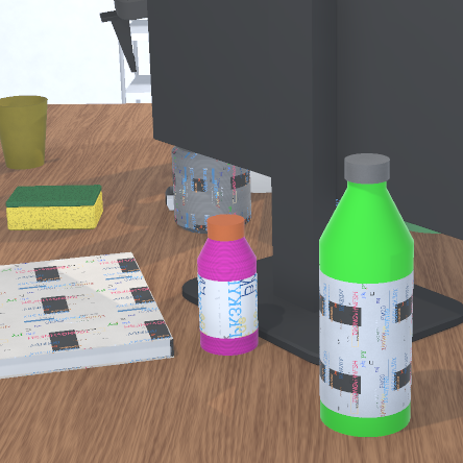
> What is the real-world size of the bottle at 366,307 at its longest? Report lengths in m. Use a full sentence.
Along its longest axis, the bottle at 366,307 measures 0.196 m.
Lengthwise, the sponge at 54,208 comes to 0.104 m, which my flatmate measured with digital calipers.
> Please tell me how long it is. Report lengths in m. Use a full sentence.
Along its longest axis, the sponge at 54,208 measures 0.104 m.
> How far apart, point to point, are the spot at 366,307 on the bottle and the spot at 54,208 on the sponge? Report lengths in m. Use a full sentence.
As the crow flies, the spot at 366,307 on the bottle to the spot at 54,208 on the sponge is 0.553 m.
